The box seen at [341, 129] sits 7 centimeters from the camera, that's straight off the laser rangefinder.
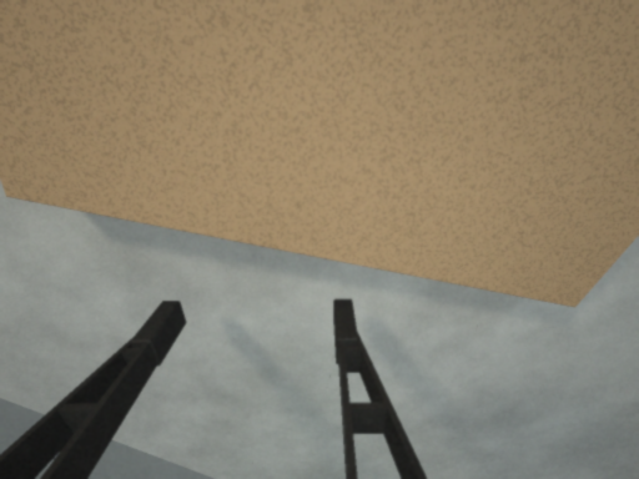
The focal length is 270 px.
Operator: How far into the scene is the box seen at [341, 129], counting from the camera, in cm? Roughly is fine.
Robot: According to the information above, 7 centimeters.
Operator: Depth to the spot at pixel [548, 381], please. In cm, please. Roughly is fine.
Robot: It's 14 centimeters away.
